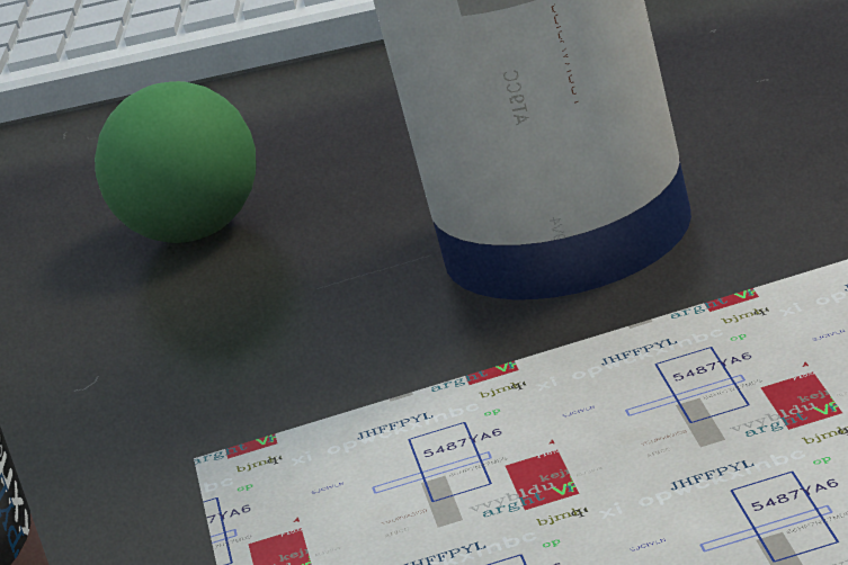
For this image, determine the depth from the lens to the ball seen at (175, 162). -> 67 cm.
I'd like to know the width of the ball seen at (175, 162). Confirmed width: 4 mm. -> About 4 cm, going by the photo. Is 4 mm a typo?
